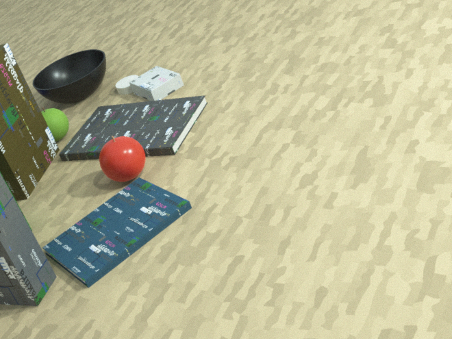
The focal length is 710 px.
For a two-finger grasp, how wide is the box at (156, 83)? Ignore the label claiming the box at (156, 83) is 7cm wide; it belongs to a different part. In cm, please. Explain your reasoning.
Depth: about 134.5 cm
Edges: (138, 95), (175, 72)
Size in pixels = sqrt((175 - 138)^2 + (95 - 72)^2) = 44 px
True size = depth * size in pixels / focal length = 134.5 * 44 / 710 = 8.3 cm
